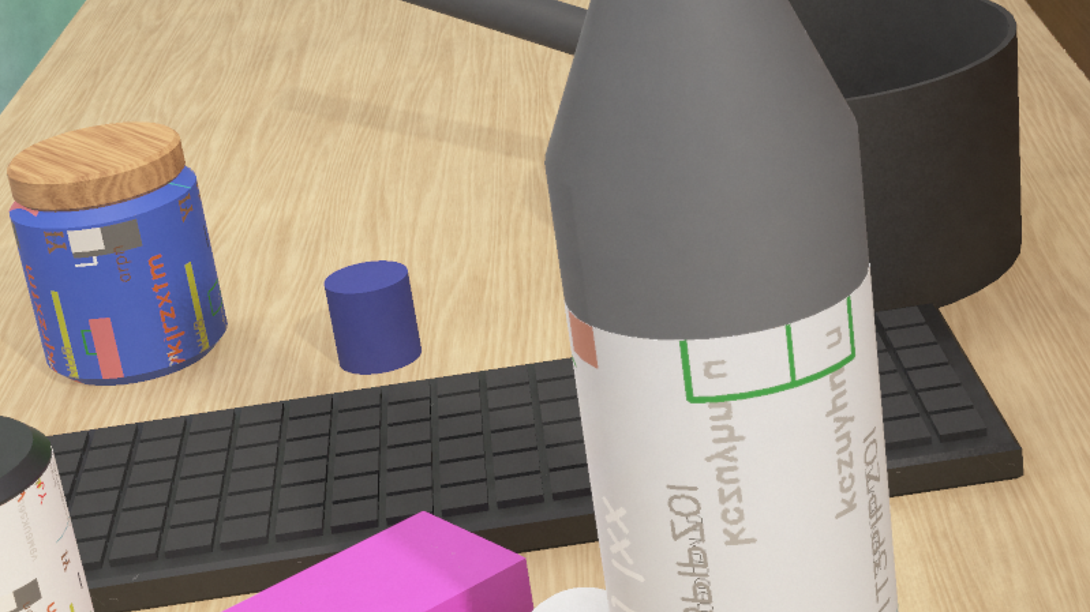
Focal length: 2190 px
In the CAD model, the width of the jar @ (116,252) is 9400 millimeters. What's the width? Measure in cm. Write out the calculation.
9400 millimeters can't be right, so I'll go by the picture.
Depth ≈ 91.7 cm
Edges: (24, 273), (207, 234)
Size in pixels = sqrt((207 - 24)^2 + (273 - 234)^2) = 187 px
True size = depth * size in pixels / focal length = 91.7 * 187 / 2190 = 7.8 cm
